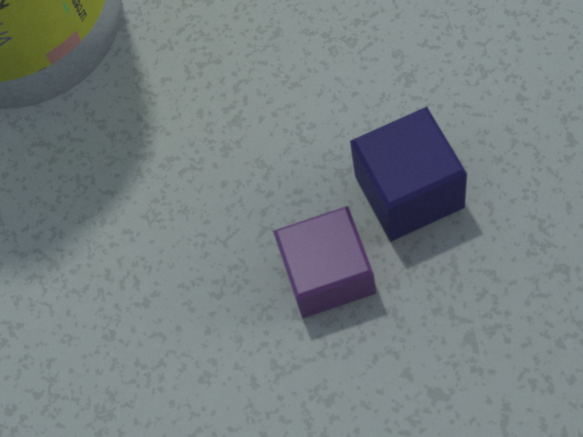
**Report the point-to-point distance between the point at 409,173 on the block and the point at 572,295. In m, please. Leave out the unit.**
0.055

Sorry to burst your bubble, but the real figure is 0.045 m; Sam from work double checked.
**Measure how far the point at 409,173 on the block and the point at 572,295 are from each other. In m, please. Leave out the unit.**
0.045

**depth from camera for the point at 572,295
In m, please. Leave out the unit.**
0.224

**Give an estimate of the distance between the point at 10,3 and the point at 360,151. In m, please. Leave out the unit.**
0.085

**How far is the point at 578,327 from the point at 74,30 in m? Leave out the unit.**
0.137

